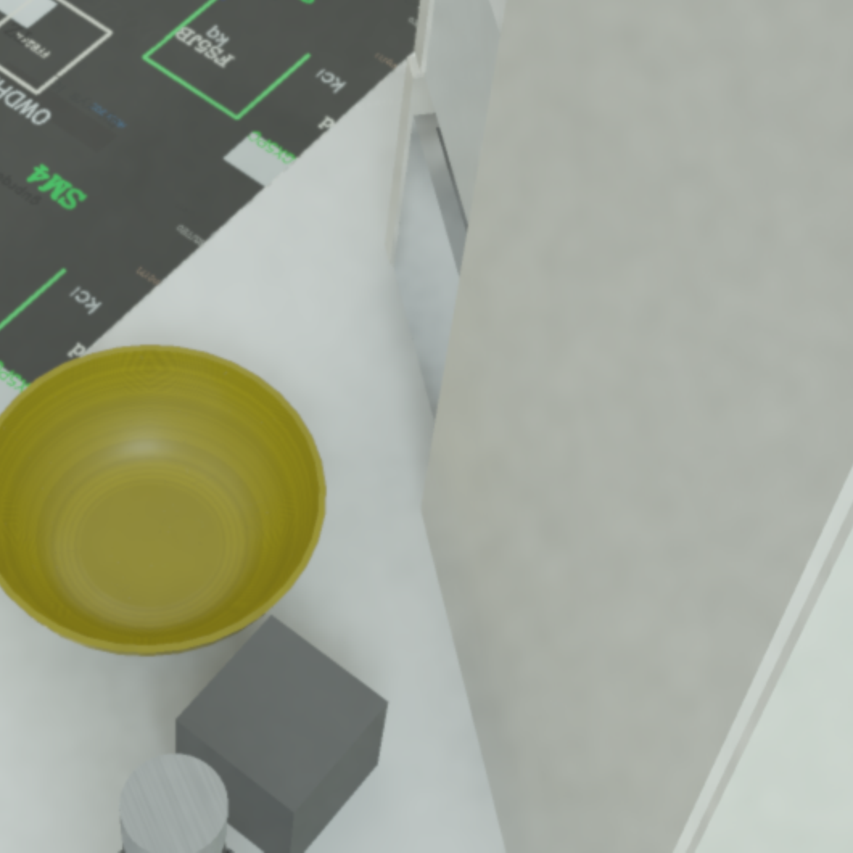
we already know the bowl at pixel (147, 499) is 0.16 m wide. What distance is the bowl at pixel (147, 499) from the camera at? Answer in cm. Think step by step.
Actual size = 16.0 cm (as stated)
Endpoints: (30, 615), (264, 381)
Size in pixels = √((264 − 30)² + (615 − 381)²) = 331 px
Focal length ≈ 2150 px
Depth = focal length × actual size ÷ size in pixels = 2150 × 16.0 ÷ 331 = 103.9 cm
